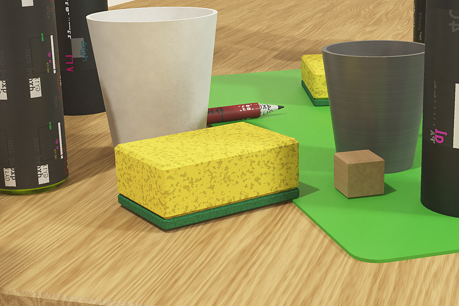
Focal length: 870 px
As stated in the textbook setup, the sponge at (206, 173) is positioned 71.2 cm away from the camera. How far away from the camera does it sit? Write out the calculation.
Depth = 71.2 cm, as given
No estimate is needed, so the answer is 71.2 cm.
